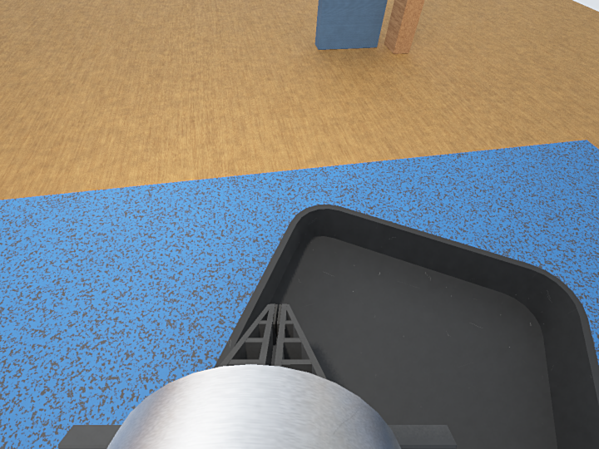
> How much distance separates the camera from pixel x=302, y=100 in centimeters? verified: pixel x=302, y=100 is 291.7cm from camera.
291.7cm.
